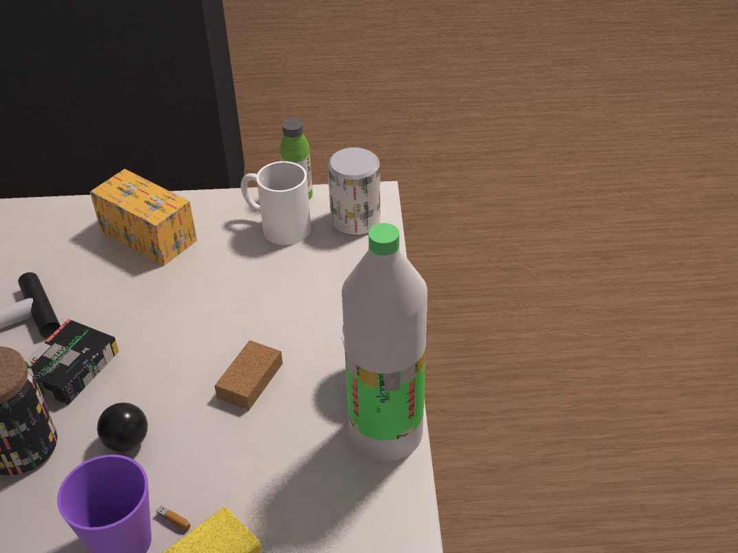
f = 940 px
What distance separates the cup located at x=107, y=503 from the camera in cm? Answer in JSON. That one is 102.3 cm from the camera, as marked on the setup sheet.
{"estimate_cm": 102.3}
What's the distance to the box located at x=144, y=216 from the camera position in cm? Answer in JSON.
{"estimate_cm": 130.7}
